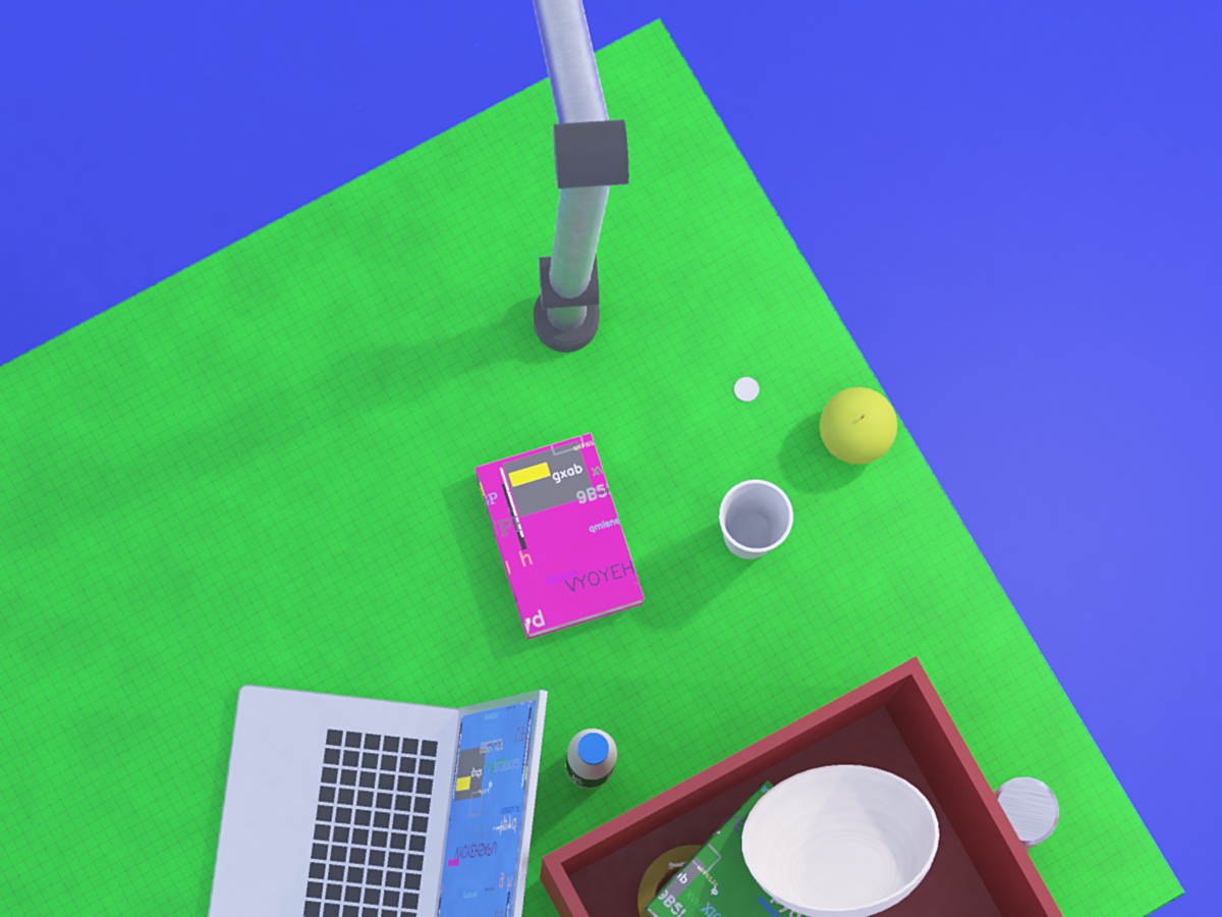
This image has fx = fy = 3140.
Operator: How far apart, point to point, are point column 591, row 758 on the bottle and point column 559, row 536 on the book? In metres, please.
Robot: 0.26
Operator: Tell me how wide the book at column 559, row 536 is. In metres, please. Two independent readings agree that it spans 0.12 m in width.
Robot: 0.12
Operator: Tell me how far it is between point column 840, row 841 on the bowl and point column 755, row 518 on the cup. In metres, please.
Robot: 0.37
